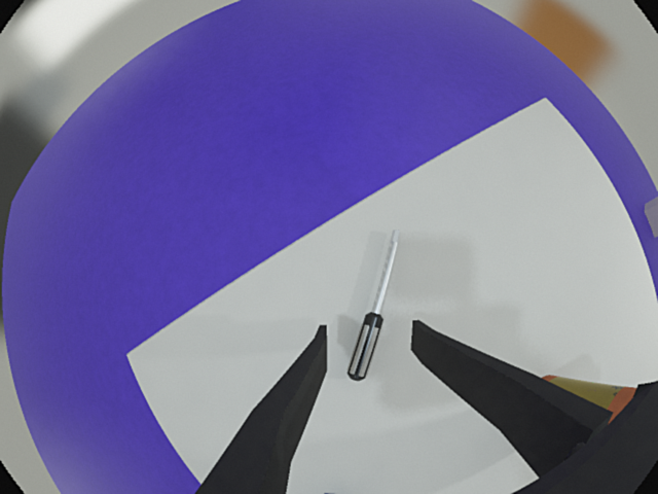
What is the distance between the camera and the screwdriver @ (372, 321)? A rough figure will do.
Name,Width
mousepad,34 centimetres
16 centimetres
